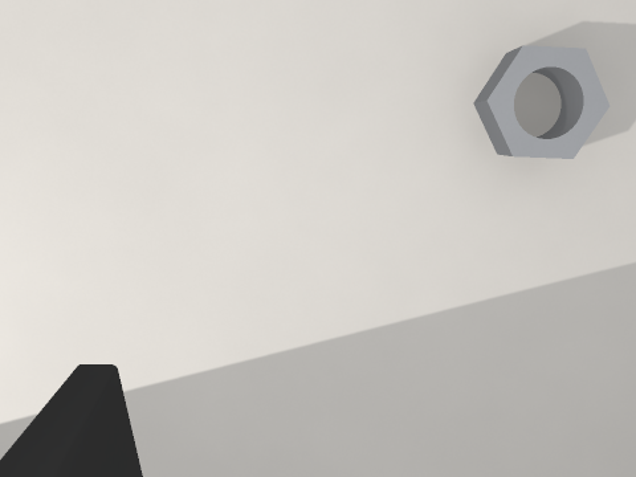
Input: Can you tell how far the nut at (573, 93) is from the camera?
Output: ~17.1 cm
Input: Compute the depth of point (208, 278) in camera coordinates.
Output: ~19.6 cm
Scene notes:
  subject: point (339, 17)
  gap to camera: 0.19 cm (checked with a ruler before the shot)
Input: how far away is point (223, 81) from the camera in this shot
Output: ~18.4 cm
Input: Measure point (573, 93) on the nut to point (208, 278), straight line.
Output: ~13.1 cm
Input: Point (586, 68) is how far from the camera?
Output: ~16.3 cm
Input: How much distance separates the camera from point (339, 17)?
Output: That 0.19 cm doesn't fit this picture. I'd estimate 17.9 cm.
